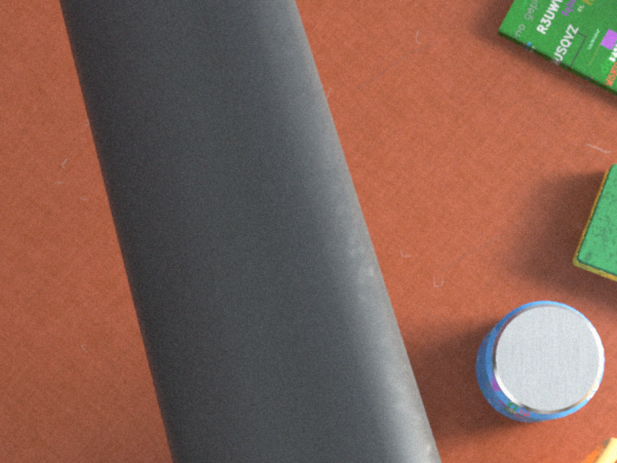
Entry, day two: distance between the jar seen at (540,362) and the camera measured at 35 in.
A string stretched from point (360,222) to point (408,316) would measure 22 in.
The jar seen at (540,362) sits 35 in from the camera.
